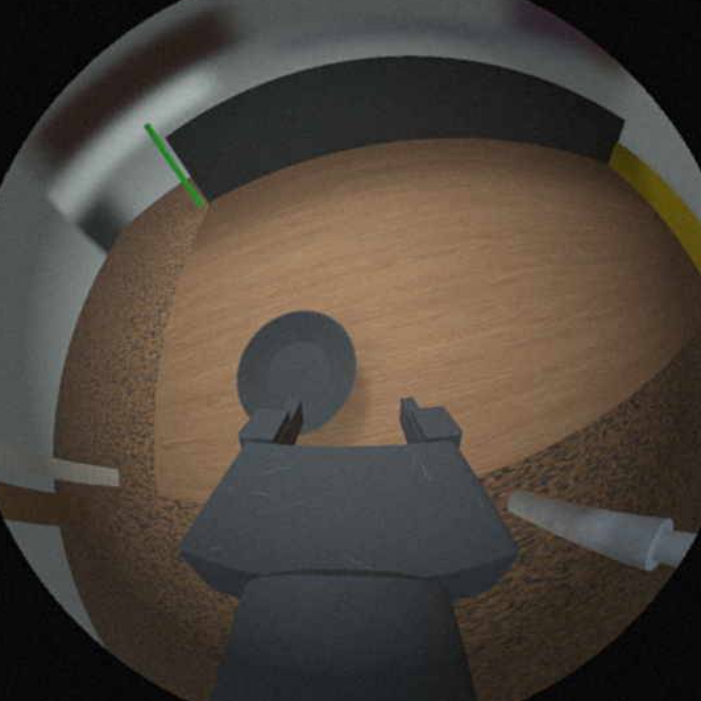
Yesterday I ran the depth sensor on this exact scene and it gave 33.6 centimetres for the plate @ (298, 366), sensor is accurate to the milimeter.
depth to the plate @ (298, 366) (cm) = 33.6
